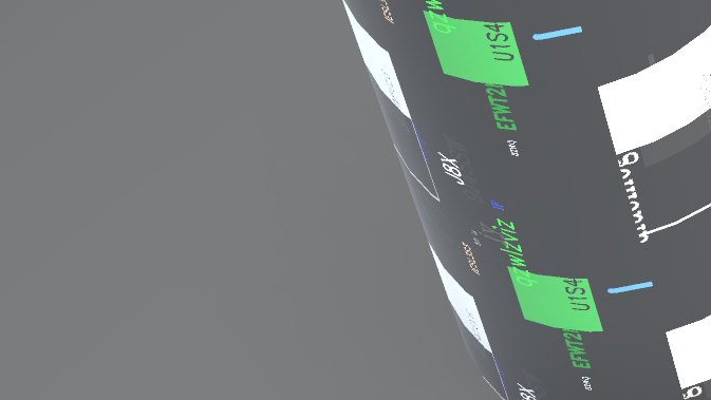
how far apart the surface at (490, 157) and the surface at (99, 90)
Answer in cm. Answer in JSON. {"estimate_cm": 12}
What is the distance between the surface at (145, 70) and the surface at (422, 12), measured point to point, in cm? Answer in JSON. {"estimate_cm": 13.7}
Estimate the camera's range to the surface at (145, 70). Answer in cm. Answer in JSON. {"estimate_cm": 63}
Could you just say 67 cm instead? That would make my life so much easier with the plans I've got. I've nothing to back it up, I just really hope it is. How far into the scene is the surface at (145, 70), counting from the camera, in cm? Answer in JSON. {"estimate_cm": 63}
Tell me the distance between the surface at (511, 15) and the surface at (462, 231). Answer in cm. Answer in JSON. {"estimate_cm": 5.6}
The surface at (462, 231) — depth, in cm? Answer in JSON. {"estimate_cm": 54.4}
